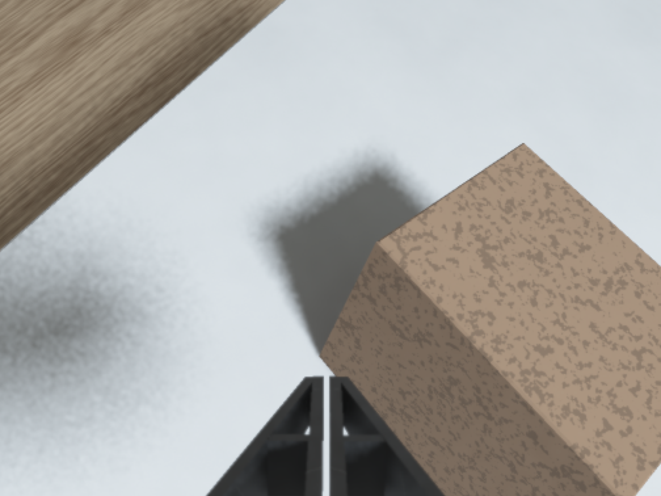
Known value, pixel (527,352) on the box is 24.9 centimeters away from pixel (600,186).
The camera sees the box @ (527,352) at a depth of 24 centimeters.
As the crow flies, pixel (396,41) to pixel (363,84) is 5.5 centimeters.
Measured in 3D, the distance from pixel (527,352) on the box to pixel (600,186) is 24.9 centimeters.
